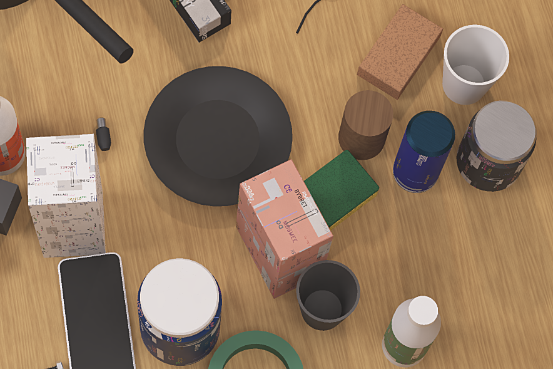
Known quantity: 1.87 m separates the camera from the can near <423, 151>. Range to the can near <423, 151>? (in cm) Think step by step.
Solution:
Depth = 187.0 cm (from the question)
Answer: 187.0 cm
